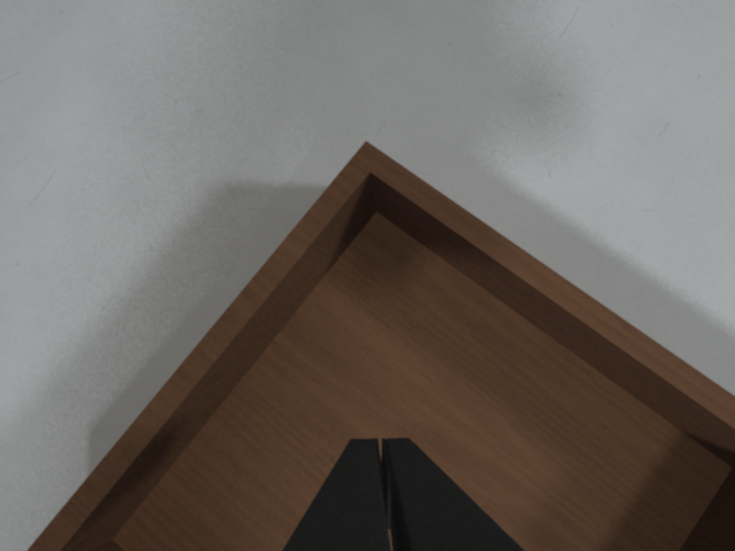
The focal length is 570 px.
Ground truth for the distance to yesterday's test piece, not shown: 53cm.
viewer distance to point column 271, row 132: 22.8cm
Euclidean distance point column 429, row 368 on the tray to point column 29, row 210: 16.9cm
